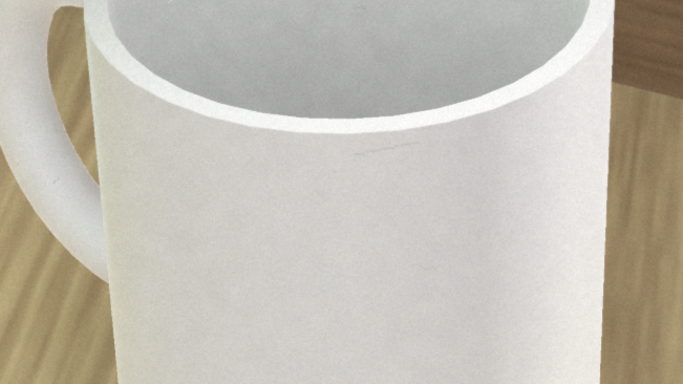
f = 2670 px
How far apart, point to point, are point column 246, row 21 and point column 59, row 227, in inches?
roughly 1.9 inches
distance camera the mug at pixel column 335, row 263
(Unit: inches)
About 12.6 inches.
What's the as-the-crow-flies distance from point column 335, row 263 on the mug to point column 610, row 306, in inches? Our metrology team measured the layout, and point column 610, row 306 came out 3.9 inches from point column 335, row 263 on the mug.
The stated value is 3.9 inches.
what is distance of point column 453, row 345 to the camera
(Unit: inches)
The depth is 12.2 inches.
